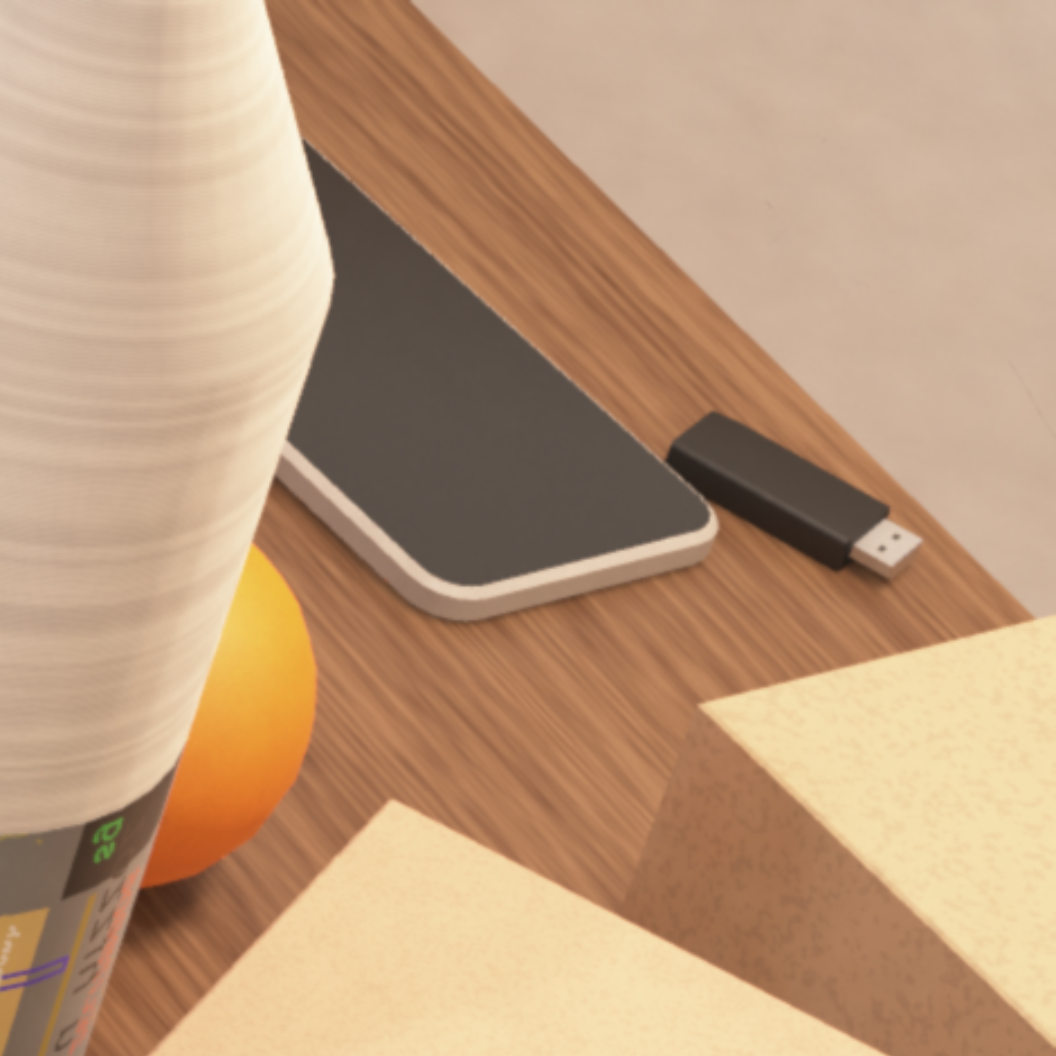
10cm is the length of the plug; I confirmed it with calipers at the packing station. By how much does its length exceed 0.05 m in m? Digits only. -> 0.05
